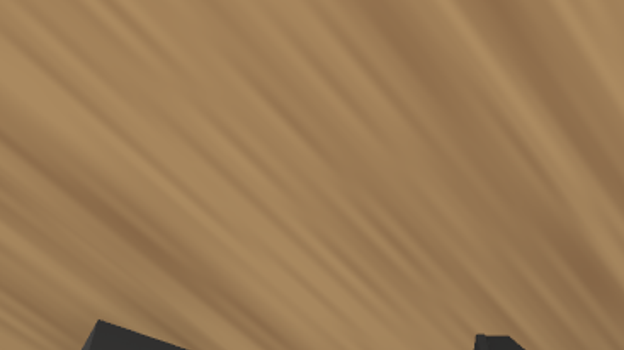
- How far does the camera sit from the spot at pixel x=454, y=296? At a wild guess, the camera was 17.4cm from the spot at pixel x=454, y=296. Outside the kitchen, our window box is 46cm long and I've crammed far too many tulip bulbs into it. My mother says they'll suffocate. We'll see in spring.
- roughly 13.6cm
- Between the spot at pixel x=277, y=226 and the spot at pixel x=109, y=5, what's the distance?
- roughly 4.7cm
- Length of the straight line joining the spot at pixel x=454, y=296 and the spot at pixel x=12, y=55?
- roughly 8.9cm
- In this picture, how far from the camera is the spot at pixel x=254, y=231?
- roughly 12.5cm
